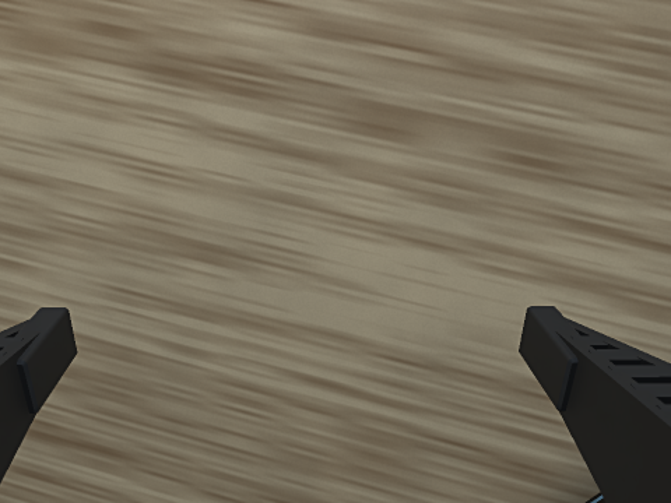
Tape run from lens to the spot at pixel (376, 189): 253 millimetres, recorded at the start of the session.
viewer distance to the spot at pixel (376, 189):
253 millimetres
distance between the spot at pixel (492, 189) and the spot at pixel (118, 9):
200 millimetres
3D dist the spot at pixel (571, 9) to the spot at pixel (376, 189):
115 millimetres
